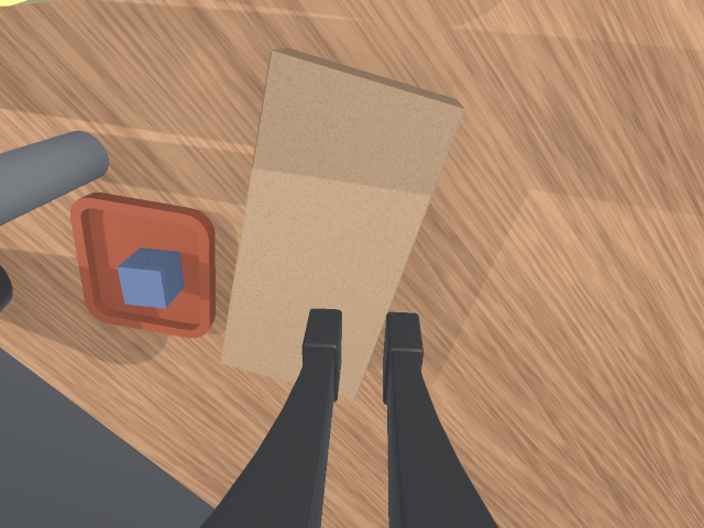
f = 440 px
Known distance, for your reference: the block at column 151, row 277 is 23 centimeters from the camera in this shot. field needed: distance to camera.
23 centimeters.

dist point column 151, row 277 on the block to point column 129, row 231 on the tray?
Approximately 3.5 centimeters.

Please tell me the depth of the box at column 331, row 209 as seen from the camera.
Approximately 19.8 centimeters.

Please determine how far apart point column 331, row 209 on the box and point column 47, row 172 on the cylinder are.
Approximately 12.3 centimeters.

